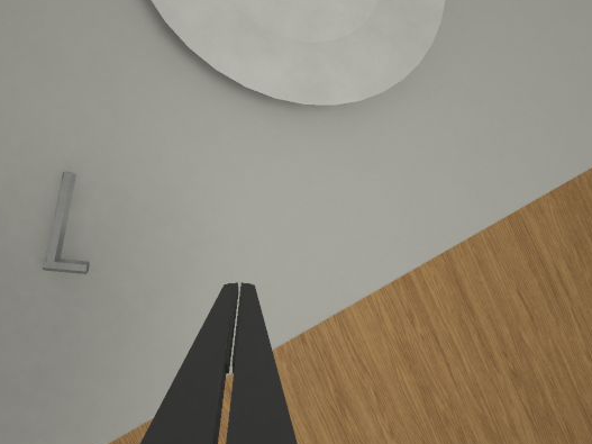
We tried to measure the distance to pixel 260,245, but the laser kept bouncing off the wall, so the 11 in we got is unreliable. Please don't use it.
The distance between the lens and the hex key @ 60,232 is 8 in.
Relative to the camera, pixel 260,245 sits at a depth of 10 in.
